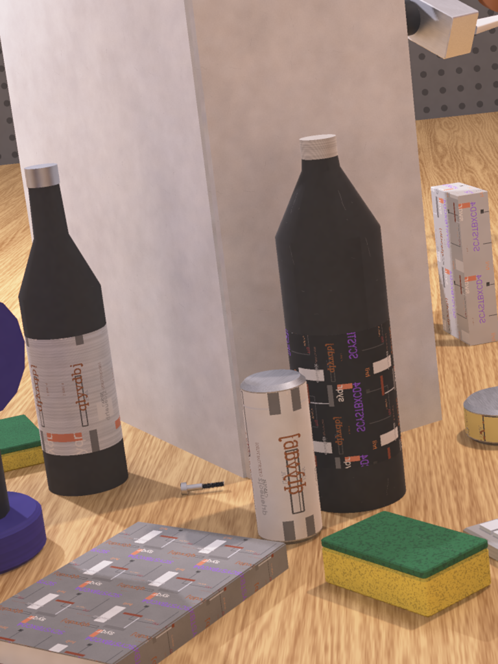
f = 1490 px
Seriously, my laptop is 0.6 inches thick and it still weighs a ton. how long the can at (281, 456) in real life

5.5 inches

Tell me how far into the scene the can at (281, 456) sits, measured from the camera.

46.3 inches

